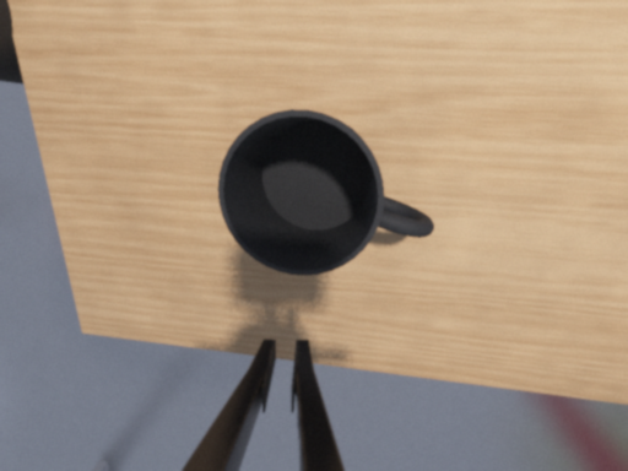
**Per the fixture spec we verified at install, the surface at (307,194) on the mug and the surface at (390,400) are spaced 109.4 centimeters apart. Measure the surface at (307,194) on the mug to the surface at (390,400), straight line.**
No need to estimate: it's 109.4 centimeters.

